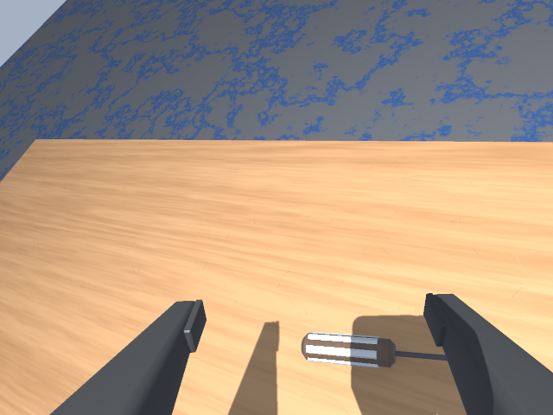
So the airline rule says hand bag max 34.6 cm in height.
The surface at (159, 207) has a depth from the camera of 41 cm.
